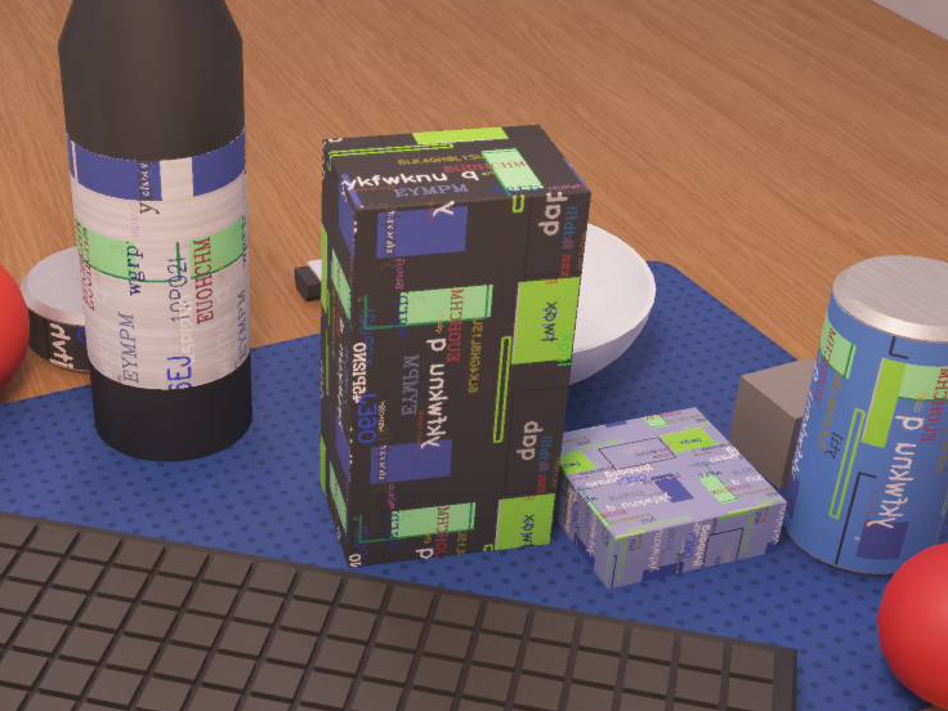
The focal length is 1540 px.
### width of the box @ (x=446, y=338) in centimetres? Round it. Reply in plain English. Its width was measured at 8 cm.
The width across the box @ (x=446, y=338) works out to 8 cm.

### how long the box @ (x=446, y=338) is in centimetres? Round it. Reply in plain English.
The overall length of the box @ (x=446, y=338) works out to 14 cm.

